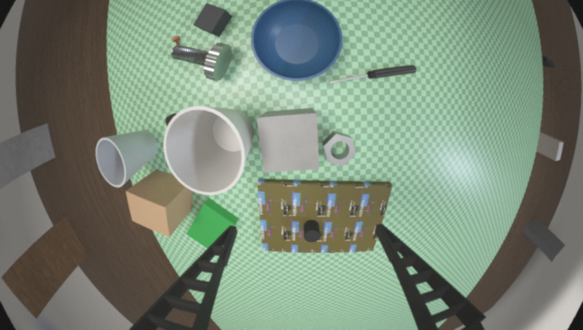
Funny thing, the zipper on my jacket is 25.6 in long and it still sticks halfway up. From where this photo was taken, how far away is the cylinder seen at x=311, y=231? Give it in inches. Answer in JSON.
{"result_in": 10.7}
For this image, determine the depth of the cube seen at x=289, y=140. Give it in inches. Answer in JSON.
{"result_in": 8.1}
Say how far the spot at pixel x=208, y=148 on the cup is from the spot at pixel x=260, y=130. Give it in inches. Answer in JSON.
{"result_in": 3.5}
